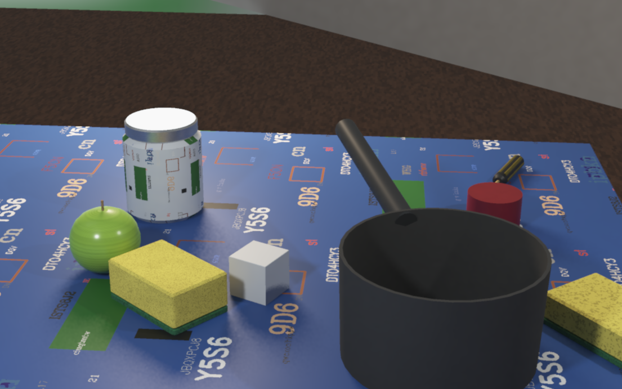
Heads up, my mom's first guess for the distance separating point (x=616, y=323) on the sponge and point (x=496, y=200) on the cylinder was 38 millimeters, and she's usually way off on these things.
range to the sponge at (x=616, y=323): 817 millimeters.
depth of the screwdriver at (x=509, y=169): 1174 millimeters.
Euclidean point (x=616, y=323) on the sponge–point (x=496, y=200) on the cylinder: 246 millimeters.
